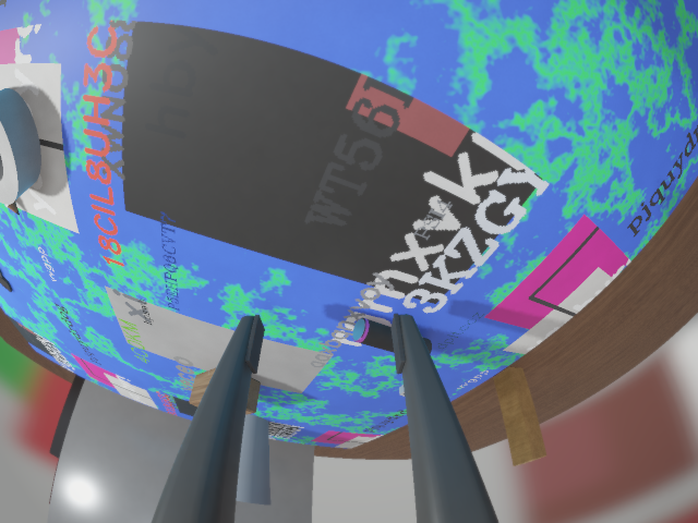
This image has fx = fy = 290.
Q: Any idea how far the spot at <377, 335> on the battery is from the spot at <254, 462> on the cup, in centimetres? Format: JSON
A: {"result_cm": 24.8}
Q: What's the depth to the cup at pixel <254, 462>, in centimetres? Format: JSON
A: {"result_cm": 26.2}
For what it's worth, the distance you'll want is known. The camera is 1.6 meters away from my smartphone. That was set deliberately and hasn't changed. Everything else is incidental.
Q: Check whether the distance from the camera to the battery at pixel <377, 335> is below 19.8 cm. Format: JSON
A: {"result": true}
